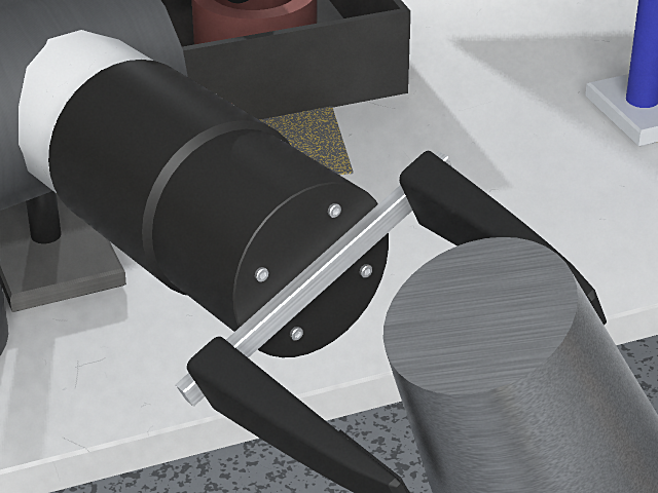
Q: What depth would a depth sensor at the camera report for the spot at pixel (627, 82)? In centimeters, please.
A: 127.2 centimetres.
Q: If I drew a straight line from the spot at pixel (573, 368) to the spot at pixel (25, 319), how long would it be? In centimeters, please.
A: 68 centimetres.
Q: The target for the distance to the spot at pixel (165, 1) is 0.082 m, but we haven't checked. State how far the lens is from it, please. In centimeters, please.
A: 141.5 centimetres.
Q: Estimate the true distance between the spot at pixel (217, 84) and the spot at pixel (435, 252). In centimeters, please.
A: 23.3 centimetres.
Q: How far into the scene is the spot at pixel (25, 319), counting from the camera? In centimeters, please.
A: 105.3 centimetres.
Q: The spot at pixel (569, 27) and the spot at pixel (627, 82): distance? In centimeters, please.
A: 12.9 centimetres.
